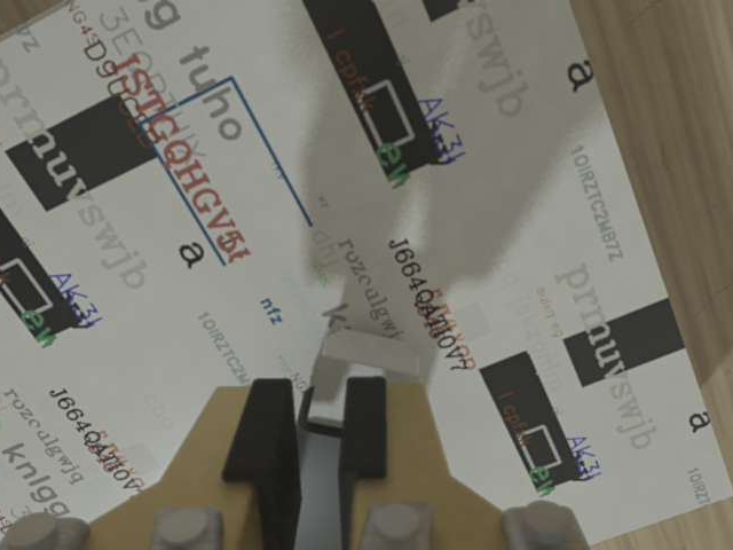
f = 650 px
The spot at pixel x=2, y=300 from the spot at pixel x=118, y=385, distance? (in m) 0.025 m.
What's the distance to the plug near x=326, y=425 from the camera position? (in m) 0.109 m.
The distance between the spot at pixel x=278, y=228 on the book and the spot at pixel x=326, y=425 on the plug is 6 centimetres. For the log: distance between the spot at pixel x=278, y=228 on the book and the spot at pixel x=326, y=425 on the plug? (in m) 0.06 m.
